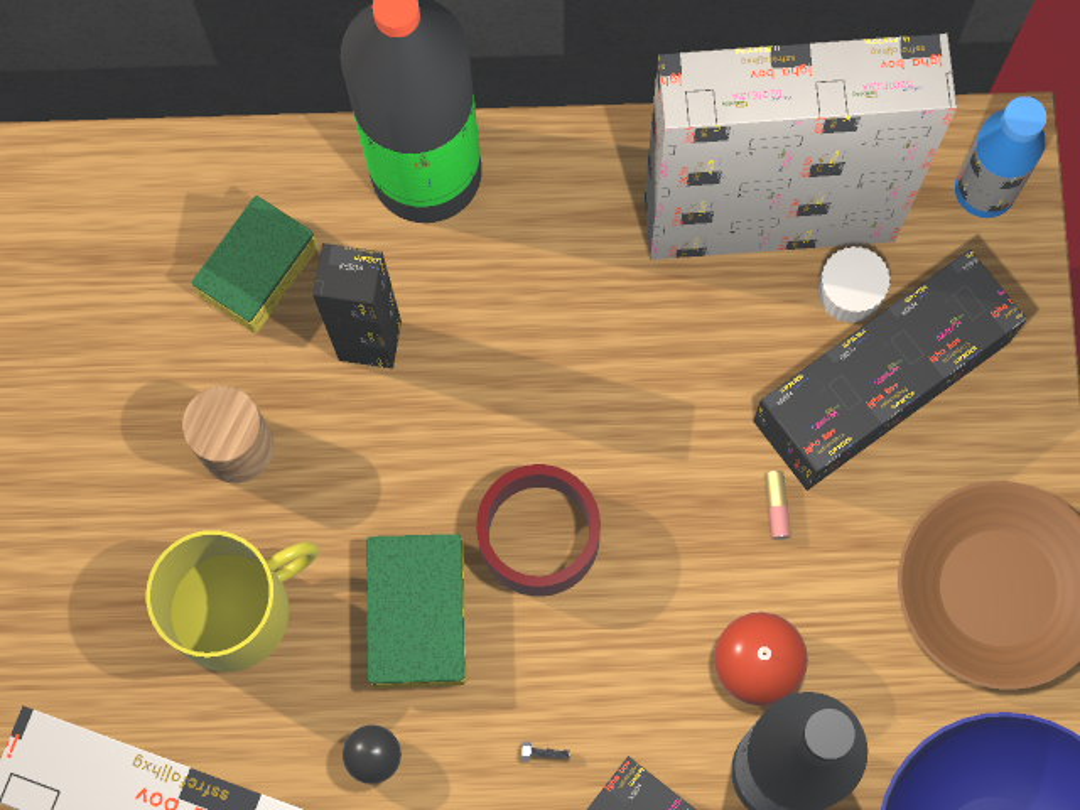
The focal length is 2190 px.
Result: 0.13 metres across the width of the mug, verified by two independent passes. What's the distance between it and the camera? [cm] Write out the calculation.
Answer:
Actual span: about 13.0 cm (from the question)
Edge pixels: (148, 592), (287, 609)
Span in the image = sqrt((287 - 148)^2 + (609 - 592)^2) = 140 px
Distance = focal length * actual span / span in the image = 2190 * 13.0 / 140 = 203.4 cm
